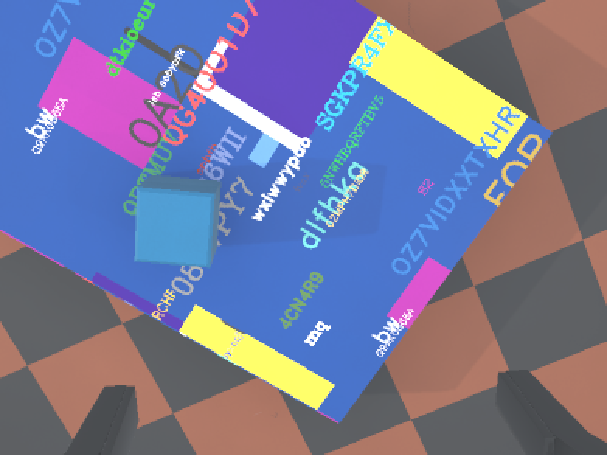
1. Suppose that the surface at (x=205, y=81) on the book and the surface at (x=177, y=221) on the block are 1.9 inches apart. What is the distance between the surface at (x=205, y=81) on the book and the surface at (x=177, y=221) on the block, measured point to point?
1.9 inches.
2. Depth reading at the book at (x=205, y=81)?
7.6 inches.
